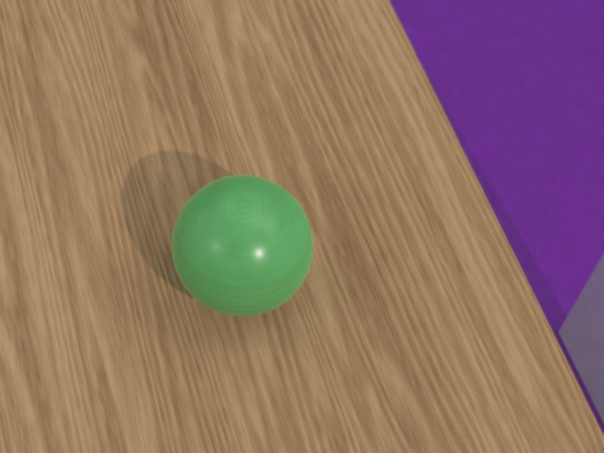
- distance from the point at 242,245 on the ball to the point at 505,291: 12.6 cm
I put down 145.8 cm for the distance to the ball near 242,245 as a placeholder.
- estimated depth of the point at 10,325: 44.1 cm
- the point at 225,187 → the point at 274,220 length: 2.4 cm
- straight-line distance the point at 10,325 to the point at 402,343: 16 cm
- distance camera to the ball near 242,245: 40.7 cm
